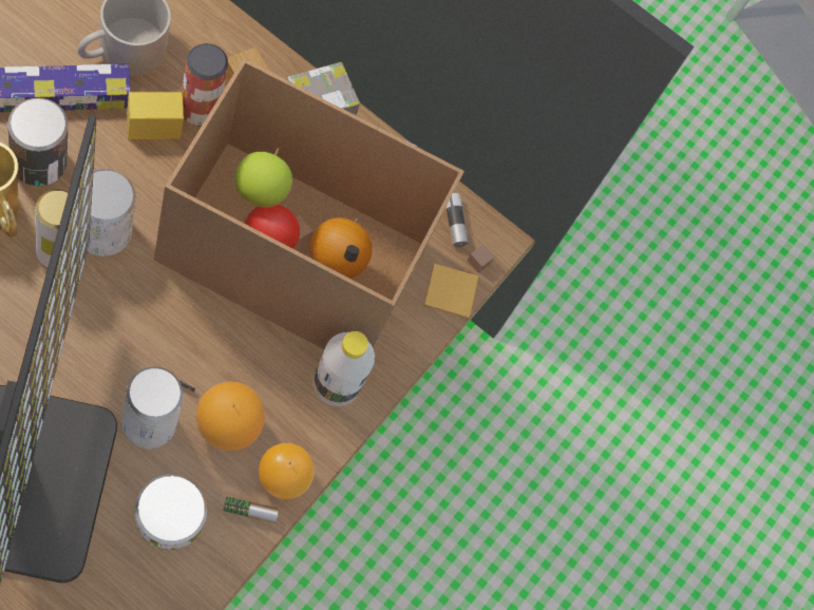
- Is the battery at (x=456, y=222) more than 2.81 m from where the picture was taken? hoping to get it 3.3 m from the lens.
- No
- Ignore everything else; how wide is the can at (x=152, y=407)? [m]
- About 0.06 m
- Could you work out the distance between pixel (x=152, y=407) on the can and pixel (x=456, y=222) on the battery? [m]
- About 0.51 m
